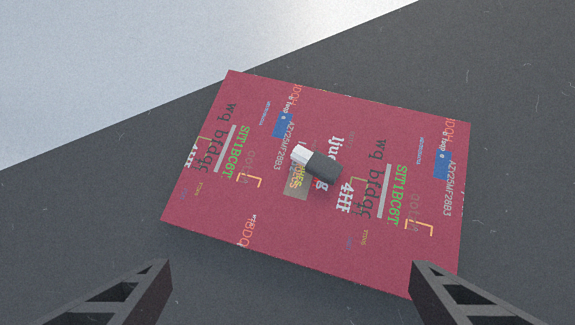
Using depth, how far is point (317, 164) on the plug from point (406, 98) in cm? ~11.9 centimeters
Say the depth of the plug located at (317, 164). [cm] ~22.6 centimeters
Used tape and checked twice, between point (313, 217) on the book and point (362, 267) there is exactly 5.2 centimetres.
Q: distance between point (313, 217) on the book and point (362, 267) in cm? 5.2 centimeters
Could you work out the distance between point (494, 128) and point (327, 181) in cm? ~17.3 centimeters
